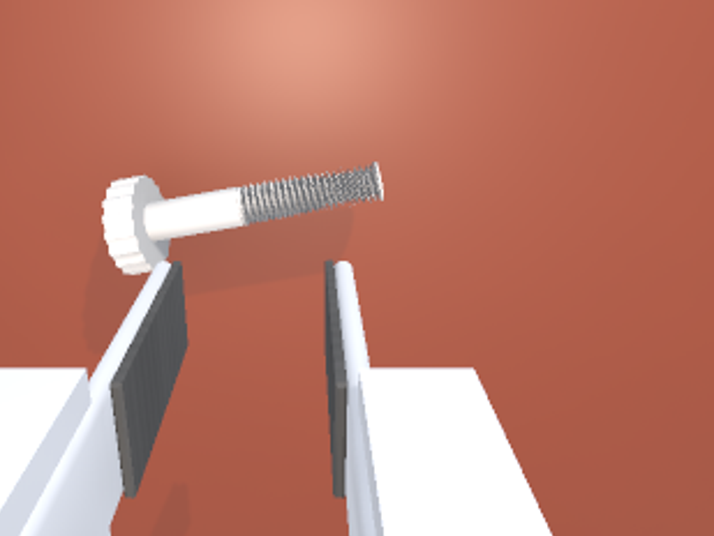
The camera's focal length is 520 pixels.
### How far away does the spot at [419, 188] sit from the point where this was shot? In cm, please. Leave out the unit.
16.7

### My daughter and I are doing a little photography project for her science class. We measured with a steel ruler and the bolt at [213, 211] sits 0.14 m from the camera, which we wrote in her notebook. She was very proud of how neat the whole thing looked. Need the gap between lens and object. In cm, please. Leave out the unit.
14

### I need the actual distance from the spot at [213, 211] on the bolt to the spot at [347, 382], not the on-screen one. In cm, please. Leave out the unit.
8.5

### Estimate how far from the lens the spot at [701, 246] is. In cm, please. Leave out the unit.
18.1

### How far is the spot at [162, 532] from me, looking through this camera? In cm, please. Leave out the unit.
22.6

